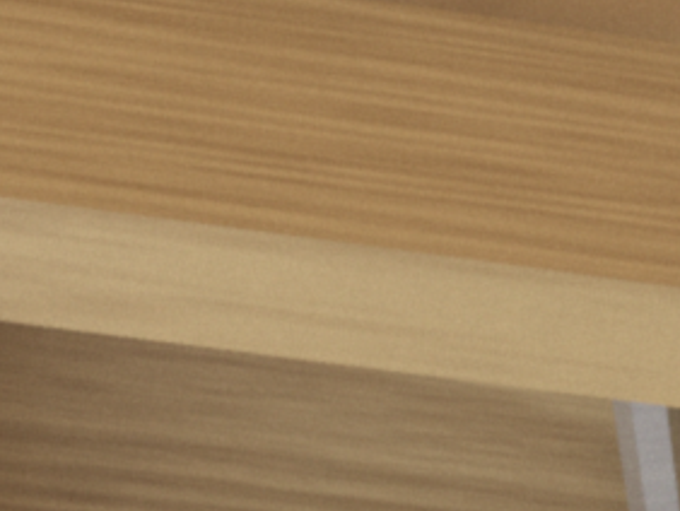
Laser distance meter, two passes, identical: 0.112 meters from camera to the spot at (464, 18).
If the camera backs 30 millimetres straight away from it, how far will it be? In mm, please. 142
